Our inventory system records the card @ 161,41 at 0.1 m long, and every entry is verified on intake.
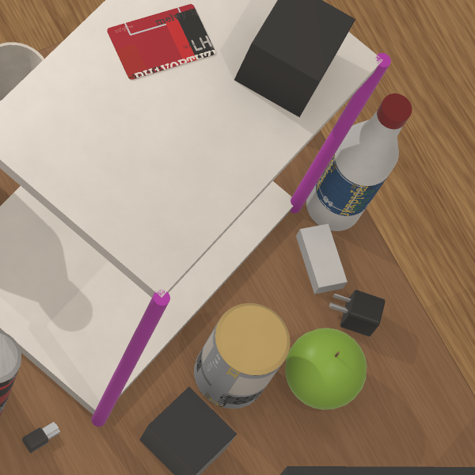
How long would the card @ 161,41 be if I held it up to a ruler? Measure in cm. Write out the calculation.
Actual size ≈ 10.0 cm (as stated)
No estimate is needed, so the answer is 10.0 cm.
